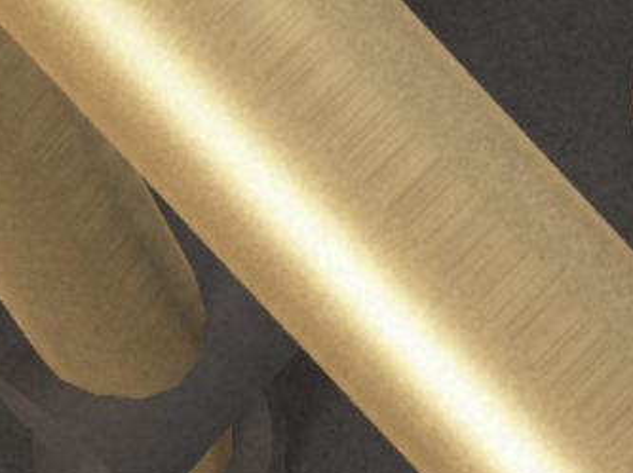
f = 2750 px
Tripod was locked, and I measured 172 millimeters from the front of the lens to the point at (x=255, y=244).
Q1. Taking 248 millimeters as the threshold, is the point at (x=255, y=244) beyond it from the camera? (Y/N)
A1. N

